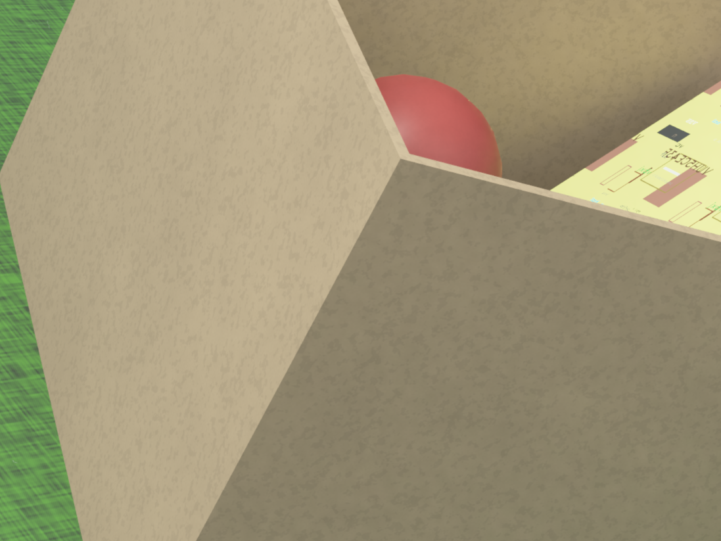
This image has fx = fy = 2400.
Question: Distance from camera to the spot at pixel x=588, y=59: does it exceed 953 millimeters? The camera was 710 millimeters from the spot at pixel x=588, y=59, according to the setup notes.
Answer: No.

